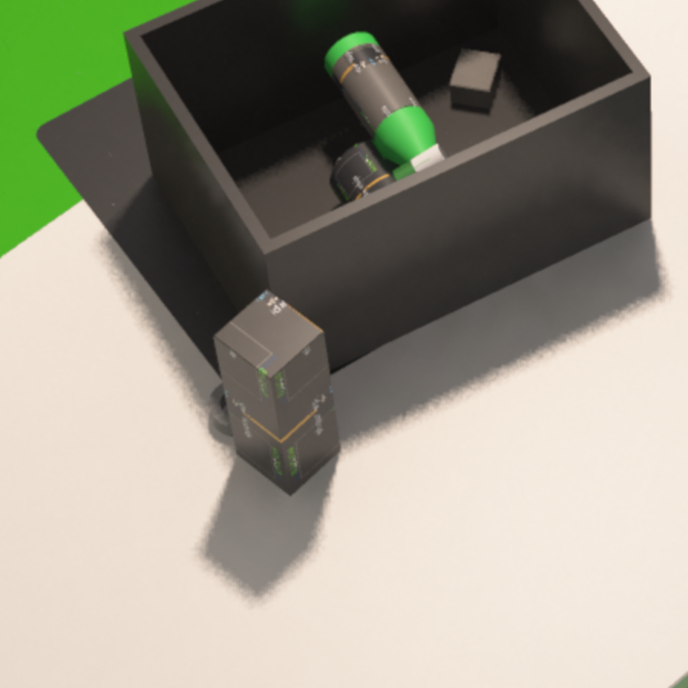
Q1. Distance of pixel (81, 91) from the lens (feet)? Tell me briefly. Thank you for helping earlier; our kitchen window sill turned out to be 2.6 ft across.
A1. In camera coordinates, pixel (81, 91) has a depth of 14.5 ft.

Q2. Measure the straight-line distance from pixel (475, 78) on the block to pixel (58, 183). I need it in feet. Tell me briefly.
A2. As the crow flies, pixel (475, 78) on the block to pixel (58, 183) is 4.1 ft.

